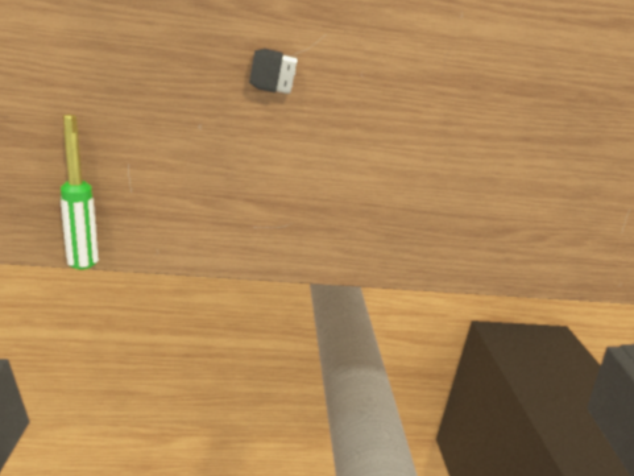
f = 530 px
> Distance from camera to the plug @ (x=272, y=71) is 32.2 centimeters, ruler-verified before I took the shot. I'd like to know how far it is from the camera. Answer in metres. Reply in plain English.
The distance between the lens and the plug @ (x=272, y=71) is 0.322 meters.
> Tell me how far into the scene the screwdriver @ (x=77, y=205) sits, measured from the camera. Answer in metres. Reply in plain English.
The screwdriver @ (x=77, y=205) is at a depth of 0.34 meters.
